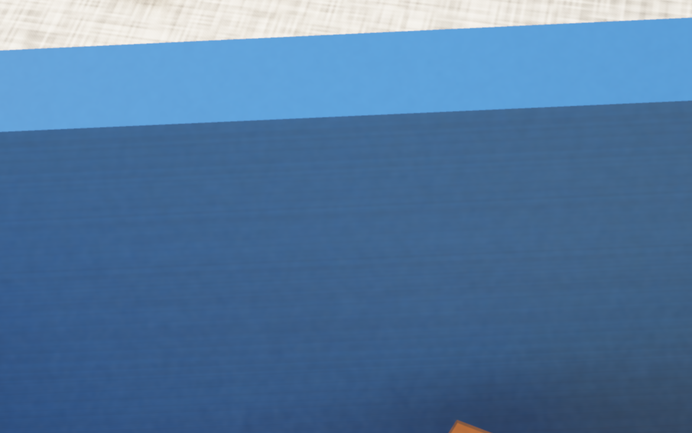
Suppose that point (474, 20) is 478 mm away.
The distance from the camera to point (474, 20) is 478 mm.
